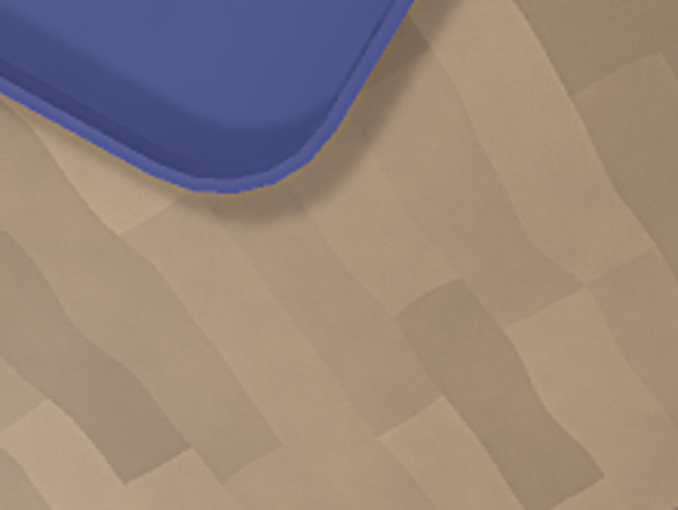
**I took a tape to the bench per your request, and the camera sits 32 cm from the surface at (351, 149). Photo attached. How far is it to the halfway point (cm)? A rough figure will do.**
16

